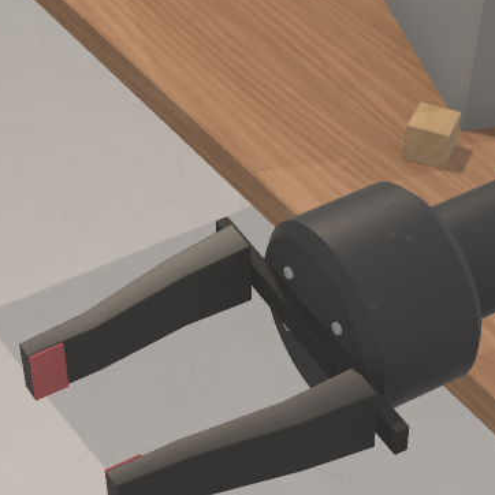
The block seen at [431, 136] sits 1.164 m from the camera.
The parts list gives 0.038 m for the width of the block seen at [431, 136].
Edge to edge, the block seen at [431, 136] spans 0.038 m.
